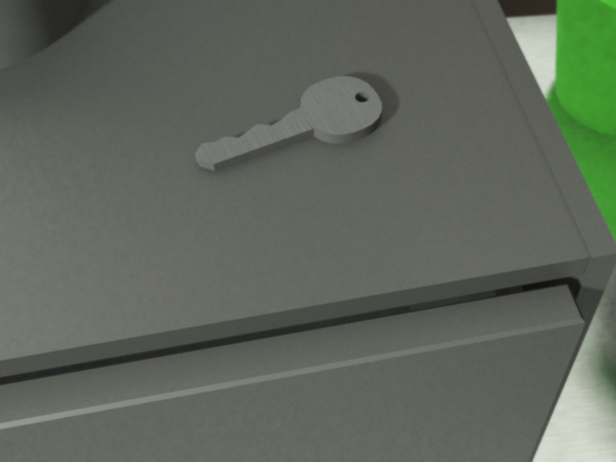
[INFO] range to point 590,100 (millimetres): 665
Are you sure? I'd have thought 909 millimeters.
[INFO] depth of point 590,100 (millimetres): 665
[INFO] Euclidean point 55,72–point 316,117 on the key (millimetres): 80
